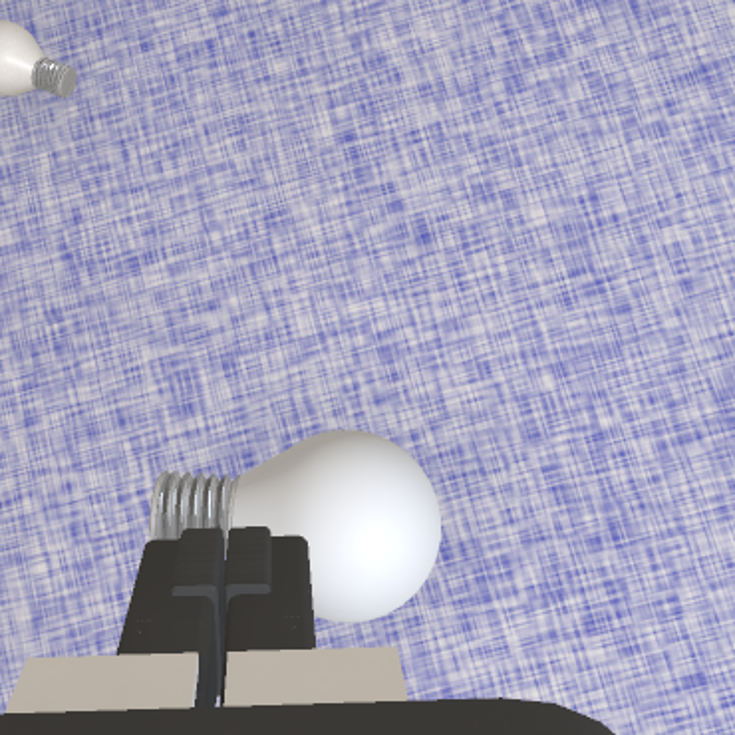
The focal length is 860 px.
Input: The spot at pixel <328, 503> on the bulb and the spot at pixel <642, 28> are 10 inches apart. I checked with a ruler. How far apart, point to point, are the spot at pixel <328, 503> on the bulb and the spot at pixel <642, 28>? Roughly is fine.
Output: Using the given value, 10 inches.
